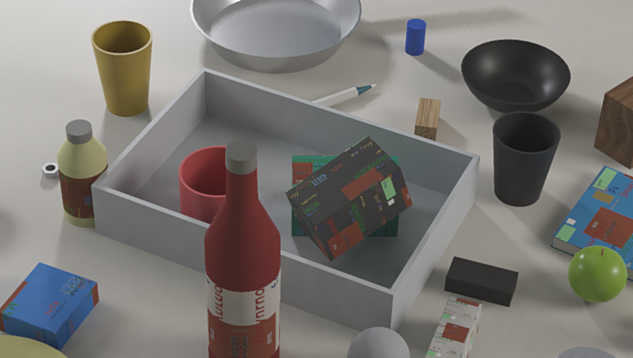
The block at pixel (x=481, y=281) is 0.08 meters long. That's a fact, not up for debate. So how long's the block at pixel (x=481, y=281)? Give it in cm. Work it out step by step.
Actual span: about 8.0 cm (given)
There's nothing to calculate: the length is 8.0 cm.
